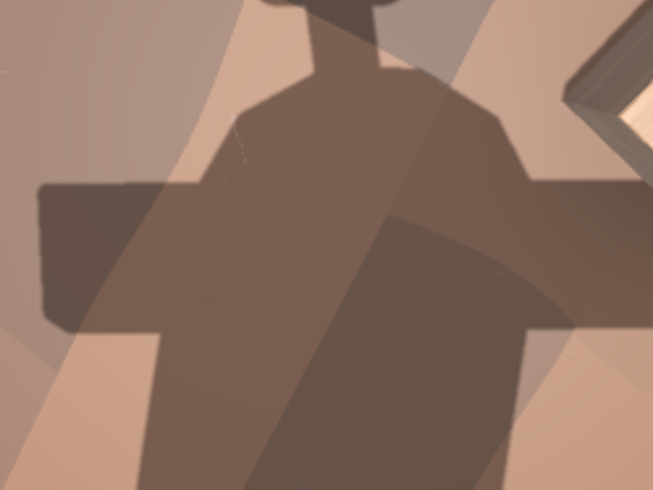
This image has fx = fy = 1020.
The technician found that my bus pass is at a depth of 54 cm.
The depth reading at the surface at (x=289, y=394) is 27 cm.
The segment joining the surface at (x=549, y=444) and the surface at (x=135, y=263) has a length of 12 cm.
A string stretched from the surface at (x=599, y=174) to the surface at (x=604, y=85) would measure 3 cm.
